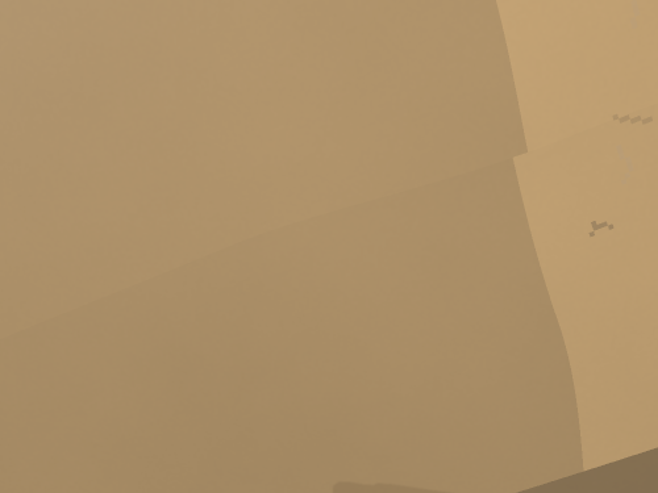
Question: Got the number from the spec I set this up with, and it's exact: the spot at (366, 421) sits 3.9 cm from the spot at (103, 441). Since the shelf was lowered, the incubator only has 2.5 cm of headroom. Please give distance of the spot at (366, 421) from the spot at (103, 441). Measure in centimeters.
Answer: 3.9 cm.

